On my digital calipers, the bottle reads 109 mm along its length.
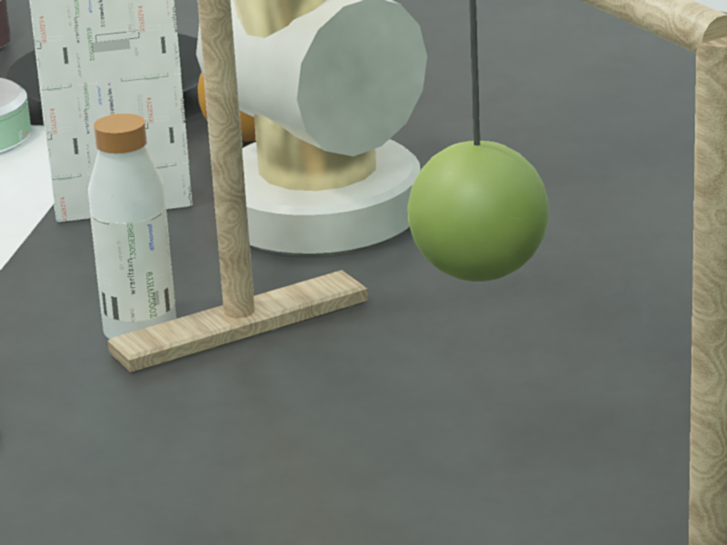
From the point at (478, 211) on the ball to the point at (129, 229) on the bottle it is 289 mm.
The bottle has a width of 37 mm.
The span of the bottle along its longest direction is 109 mm.
